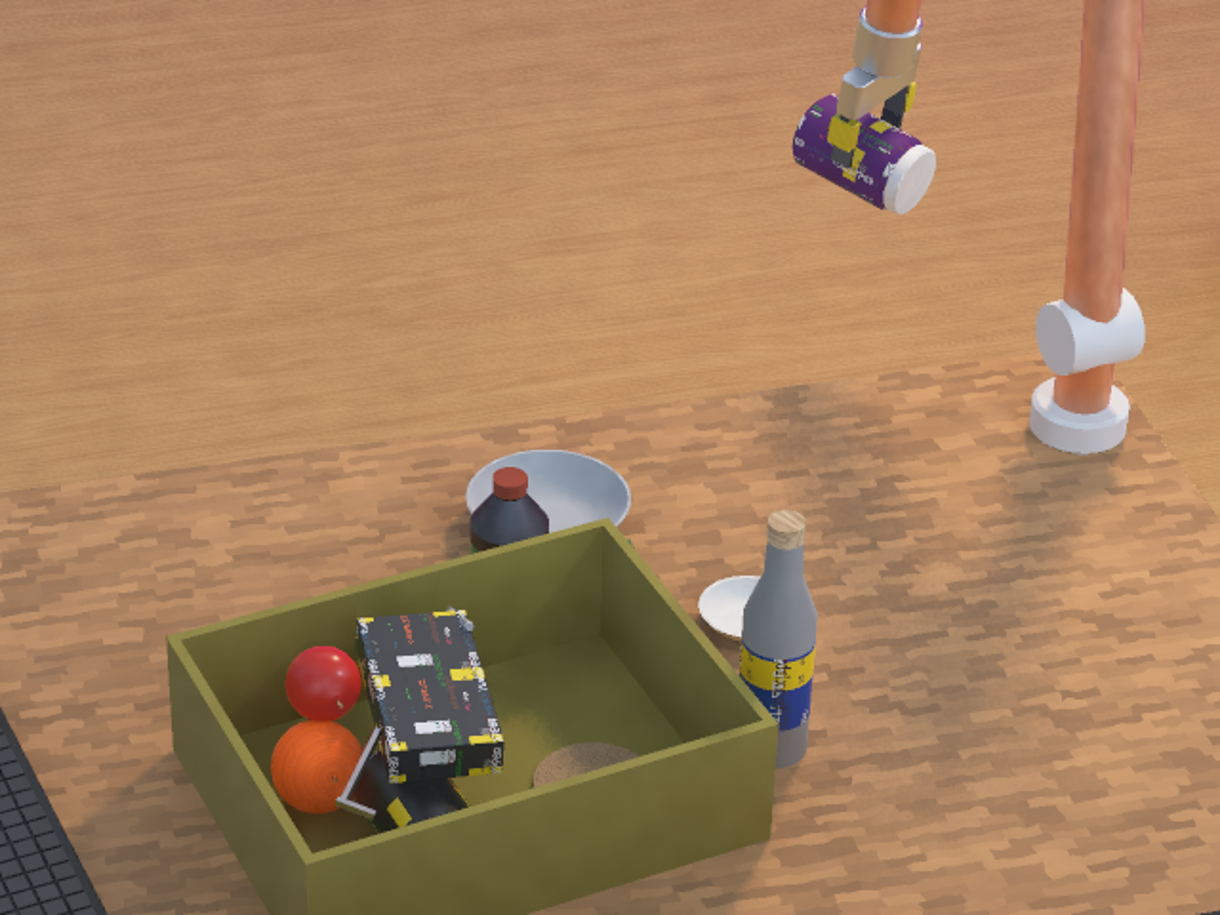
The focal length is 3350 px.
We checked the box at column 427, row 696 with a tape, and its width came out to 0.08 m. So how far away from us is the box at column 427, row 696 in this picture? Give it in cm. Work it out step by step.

True size = 8.0 cm (given)
Edges: (370, 710), (485, 681)
Apparent size = sqrt((485 - 370)**2 + (710 - 681)**2) = 119 px
Depth = focal length * true size / apparent size = 3350 * 8.0 / 119 = 225.2 cm
